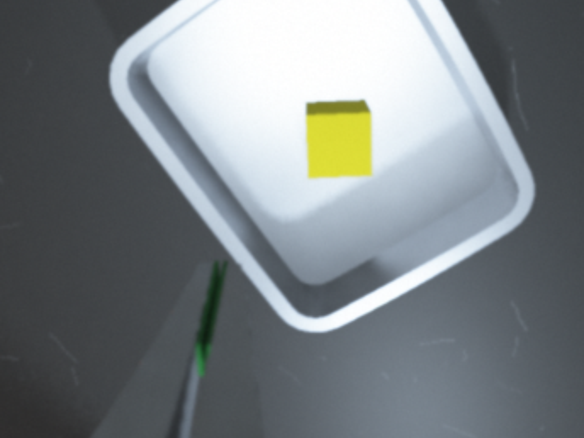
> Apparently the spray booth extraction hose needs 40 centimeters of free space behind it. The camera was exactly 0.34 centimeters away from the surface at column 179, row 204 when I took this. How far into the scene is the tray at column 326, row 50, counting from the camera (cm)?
24.5 centimeters
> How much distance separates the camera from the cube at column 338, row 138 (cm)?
23.3 centimeters
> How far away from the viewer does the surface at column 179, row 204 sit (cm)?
It looks closer to 28.4 centimeters, so I'd double-check that 0.34 centimeters.
